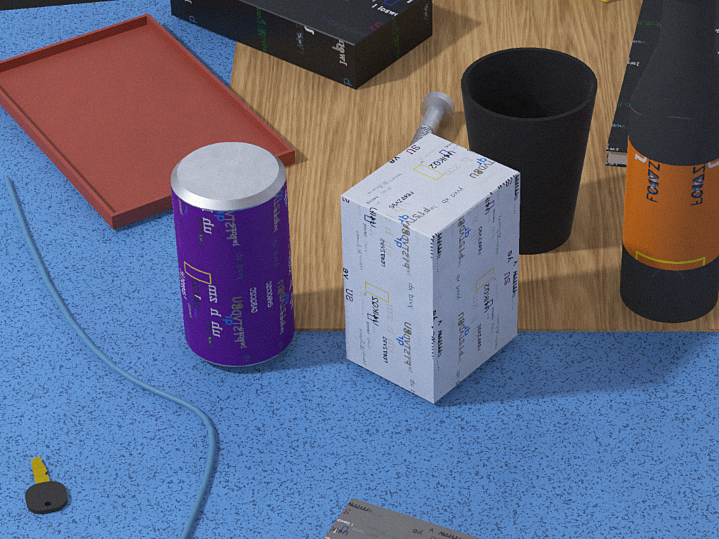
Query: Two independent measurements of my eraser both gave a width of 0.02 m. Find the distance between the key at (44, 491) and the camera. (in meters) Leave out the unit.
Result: 1.25
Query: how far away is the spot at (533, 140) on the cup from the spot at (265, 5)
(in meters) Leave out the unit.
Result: 0.32
